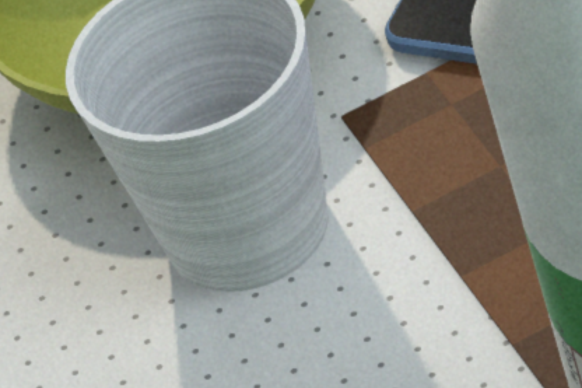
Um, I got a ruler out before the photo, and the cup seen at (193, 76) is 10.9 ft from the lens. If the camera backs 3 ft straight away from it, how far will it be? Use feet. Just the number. 13.9
